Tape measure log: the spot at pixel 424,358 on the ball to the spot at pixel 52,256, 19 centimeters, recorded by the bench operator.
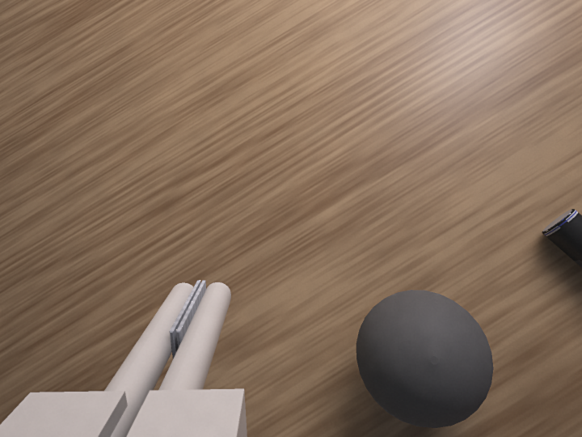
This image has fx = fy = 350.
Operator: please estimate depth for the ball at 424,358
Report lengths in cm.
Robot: 11
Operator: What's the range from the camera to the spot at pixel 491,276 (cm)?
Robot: 15
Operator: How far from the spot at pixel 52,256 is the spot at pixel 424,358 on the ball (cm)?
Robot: 19
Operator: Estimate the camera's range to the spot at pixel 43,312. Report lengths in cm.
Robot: 18
